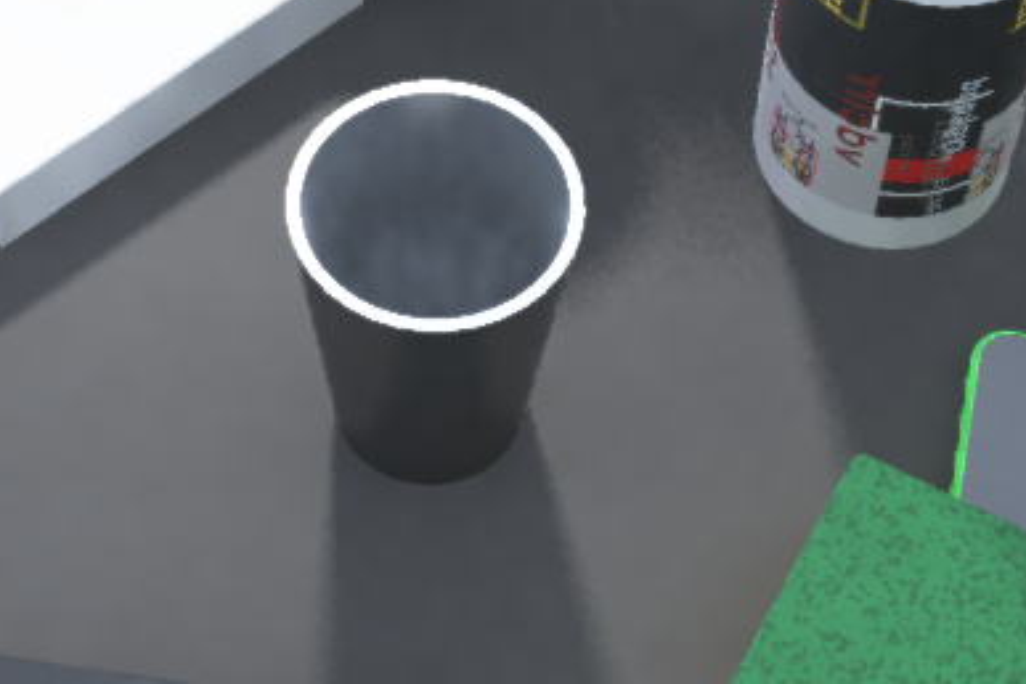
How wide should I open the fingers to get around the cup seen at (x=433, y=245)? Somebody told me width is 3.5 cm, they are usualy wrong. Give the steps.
Depth ≈ 76.2 cm
Opposite edges: (312, 312), (577, 245)
Size in the image = √((577 - 312)² + (312 - 245)²) = 273 px
Focal length ≈ 3310 px
Physical size = depth × size in the image / focal length = 76.2 × 273 / 3310 = 6.3 cm
